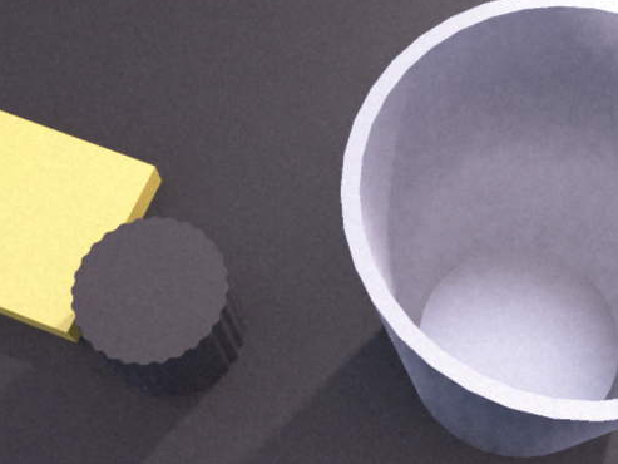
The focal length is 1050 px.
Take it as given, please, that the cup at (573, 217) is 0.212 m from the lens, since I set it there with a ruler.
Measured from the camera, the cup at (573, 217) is 0.212 m away.
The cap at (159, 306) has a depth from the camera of 0.206 m.
